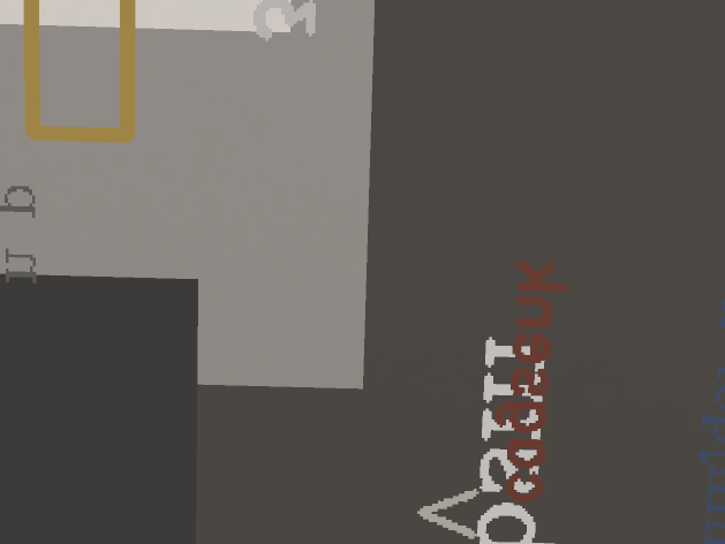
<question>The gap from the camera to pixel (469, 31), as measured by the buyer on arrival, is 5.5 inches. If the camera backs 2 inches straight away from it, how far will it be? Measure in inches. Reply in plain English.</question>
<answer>It works out to 7.5 inches.</answer>
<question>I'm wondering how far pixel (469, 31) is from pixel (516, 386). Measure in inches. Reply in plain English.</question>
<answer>Between pixel (516, 386) and pixel (469, 31), the distance is 0.7 inches.</answer>
